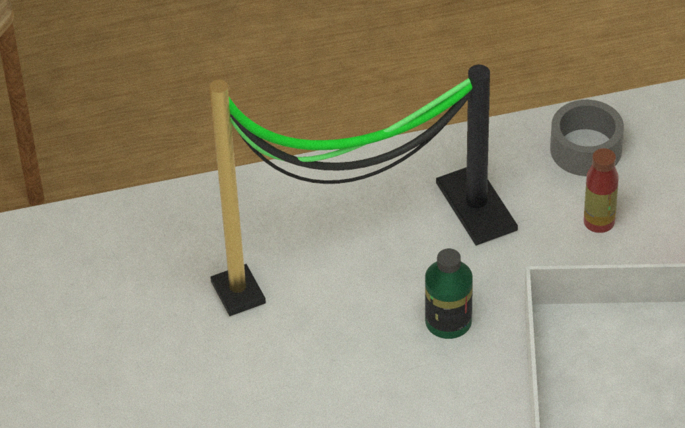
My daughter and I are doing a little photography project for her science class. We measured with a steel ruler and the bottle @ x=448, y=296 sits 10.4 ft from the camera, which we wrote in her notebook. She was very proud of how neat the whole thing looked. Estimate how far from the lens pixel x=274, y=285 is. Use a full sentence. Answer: The range from the camera to pixel x=274, y=285 is 10.8 ft.
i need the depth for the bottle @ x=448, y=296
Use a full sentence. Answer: Along the camera's viewing axis, the bottle @ x=448, y=296 is 10.4 ft out.
